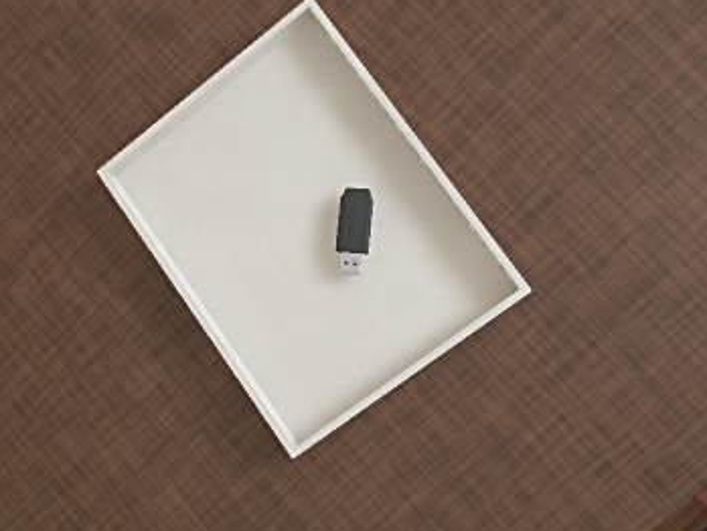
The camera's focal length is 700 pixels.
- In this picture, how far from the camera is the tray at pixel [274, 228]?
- 41.6cm.
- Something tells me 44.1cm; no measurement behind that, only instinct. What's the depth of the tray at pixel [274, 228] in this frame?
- 41.6cm.
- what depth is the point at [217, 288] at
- 41.7cm.
